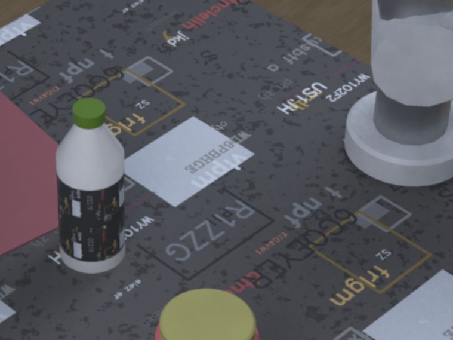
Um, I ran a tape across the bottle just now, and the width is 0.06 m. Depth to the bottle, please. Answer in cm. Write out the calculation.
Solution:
Physical size ≈ 6.0 cm (your figure)
Endpoints: (56, 186), (124, 184)
Size in the image = √((124 − 56)² + (186 − 184)²) = 68 px
Focal length ≈ 1700 px
Distance from the camera = focal length × physical size / size in the image = 1700 × 6.0 / 68 = 150.0 cm
